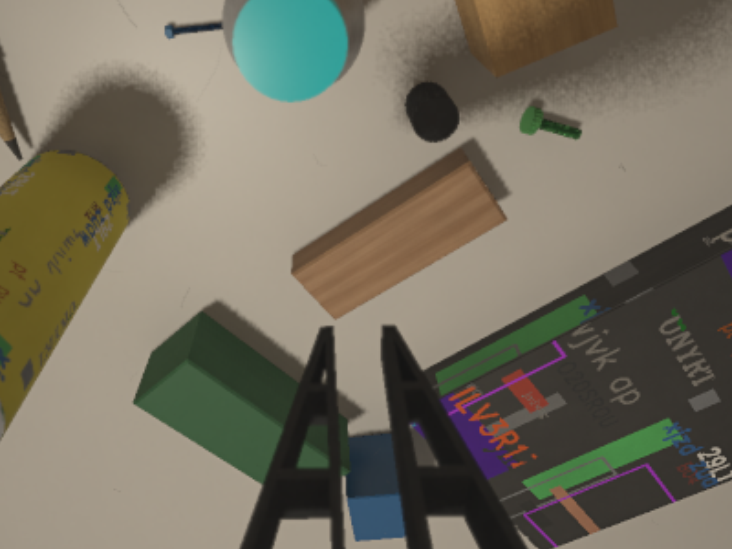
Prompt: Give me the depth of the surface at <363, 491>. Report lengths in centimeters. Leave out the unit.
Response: 33

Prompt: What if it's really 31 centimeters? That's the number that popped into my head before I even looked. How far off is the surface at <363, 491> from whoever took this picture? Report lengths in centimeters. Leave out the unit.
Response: 33

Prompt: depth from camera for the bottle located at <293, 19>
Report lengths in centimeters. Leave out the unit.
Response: 13

